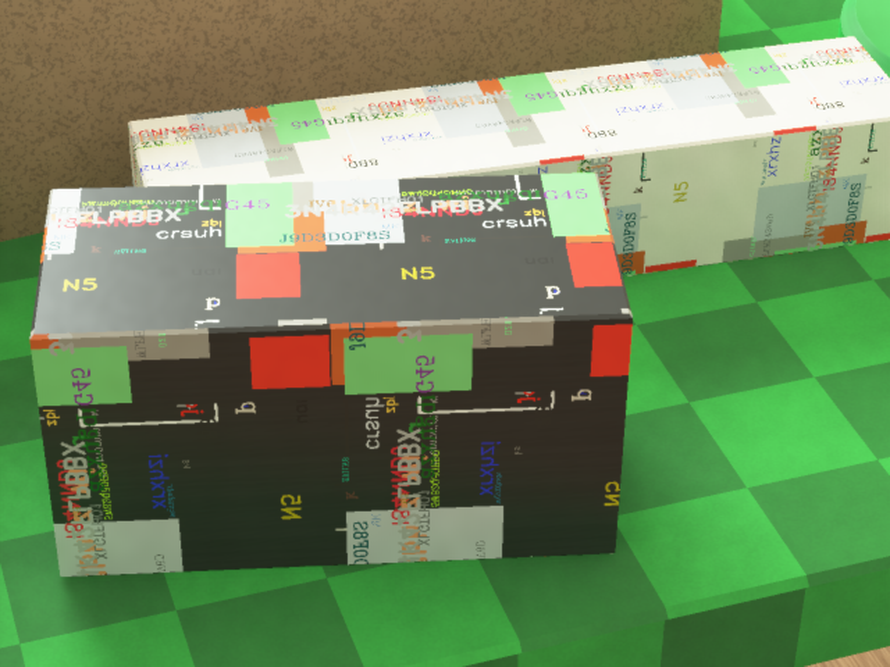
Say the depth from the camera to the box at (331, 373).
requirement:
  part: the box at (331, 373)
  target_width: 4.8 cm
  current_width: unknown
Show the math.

Real size ~ 8.8 cm
Opposite edges: (325, 181), (339, 564)
Size in pixels = sqrt((339 - 325)**2 + (564 - 181)**2) = 383 px
Focal length ~ 2160 px
Distance from the camera = focal length * real size / size in pixels = 2160 * 8.8 / 383 = 49.6 cm
